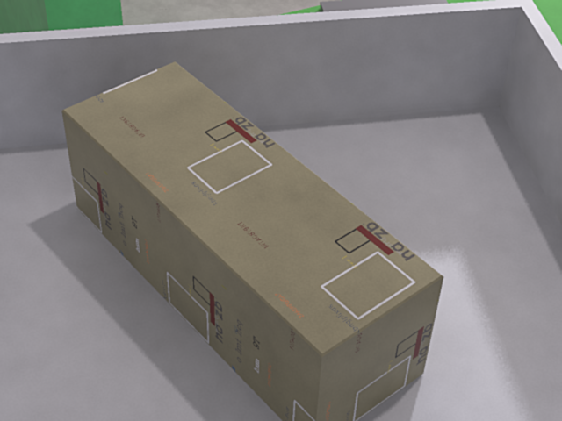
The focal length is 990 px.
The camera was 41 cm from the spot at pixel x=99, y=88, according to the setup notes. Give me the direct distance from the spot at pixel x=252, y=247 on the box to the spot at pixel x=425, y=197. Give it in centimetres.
12 cm
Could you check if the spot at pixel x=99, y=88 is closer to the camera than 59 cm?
yep
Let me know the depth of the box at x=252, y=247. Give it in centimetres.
31 cm
